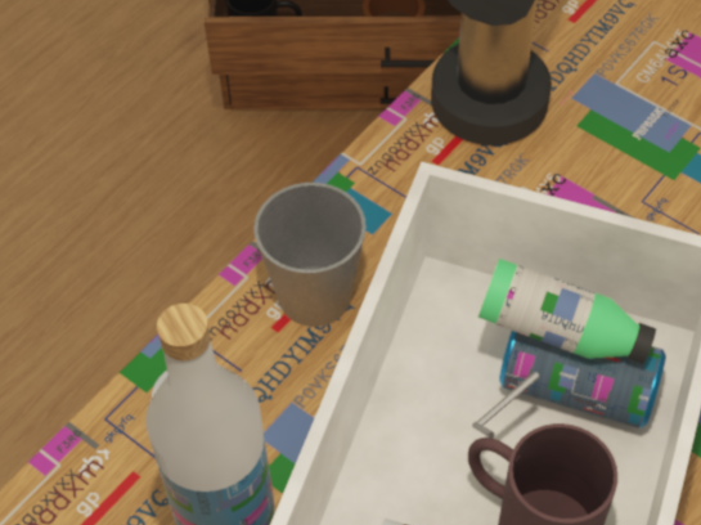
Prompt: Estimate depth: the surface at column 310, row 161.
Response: It's roughly 224.5 cm from the lens.

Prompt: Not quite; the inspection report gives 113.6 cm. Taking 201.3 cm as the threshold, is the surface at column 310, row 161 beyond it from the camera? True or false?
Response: False.

